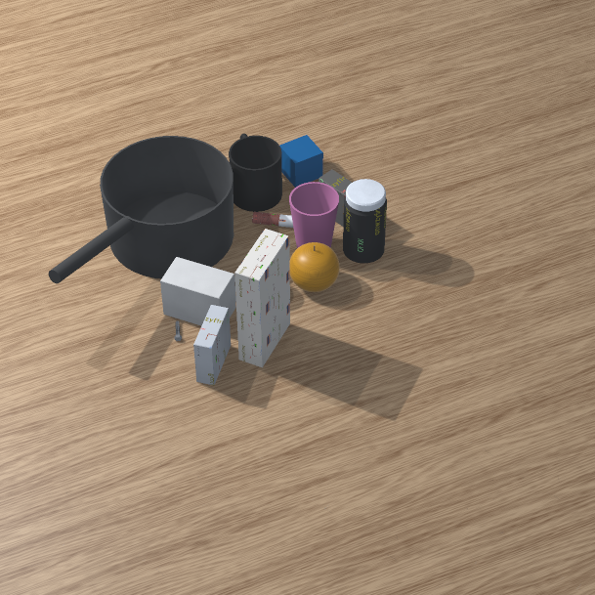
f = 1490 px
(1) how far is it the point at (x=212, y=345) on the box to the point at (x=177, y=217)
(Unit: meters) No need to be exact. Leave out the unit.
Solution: 0.4
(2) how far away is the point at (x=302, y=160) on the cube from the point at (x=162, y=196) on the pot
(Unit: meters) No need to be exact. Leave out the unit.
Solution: 0.2
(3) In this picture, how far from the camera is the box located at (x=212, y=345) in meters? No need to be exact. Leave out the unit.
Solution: 2.1
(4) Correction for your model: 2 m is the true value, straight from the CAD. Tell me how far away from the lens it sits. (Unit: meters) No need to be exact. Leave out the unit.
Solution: 2
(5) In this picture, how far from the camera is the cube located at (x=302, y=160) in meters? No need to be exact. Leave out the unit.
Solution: 2.3
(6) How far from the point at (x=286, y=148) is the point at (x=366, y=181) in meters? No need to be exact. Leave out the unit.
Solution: 0.2
